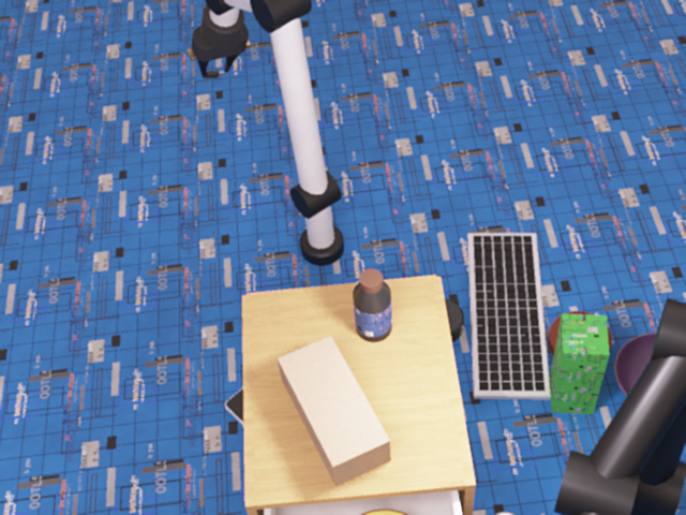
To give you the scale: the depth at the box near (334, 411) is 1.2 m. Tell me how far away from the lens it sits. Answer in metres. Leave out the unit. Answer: 1.2
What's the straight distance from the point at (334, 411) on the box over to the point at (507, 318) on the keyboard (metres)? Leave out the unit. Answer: 0.63
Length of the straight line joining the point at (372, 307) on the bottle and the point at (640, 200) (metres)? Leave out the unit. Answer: 0.86
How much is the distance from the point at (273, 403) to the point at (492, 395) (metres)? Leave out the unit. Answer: 0.52
